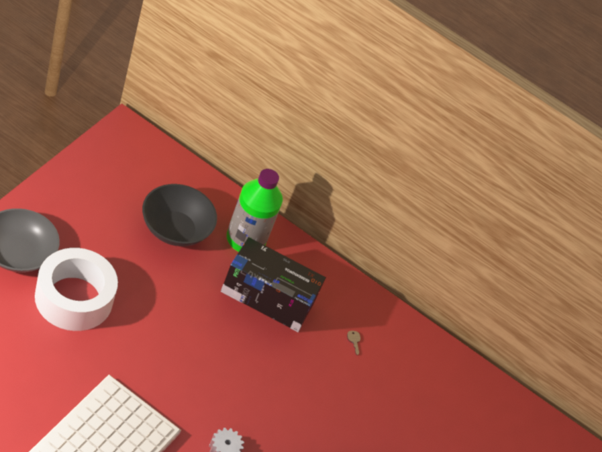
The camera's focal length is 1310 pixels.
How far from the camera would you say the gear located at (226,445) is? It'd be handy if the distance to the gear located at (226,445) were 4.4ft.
About 5.9ft
